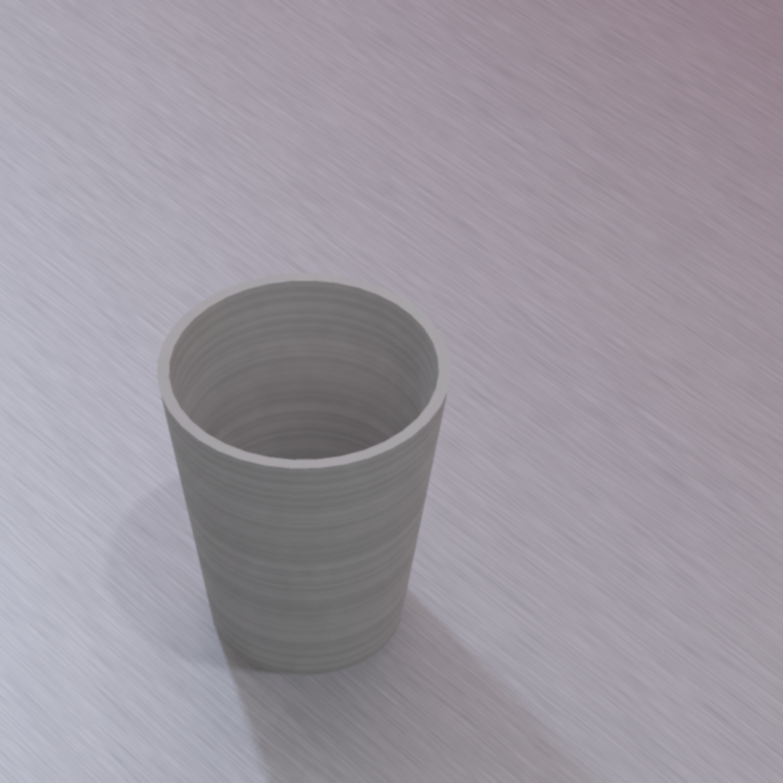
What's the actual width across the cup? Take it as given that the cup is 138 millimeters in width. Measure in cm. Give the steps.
Actual size ≈ 13.8 cm (from the question)
There's nothing to calculate: the width is 13.8 cm.
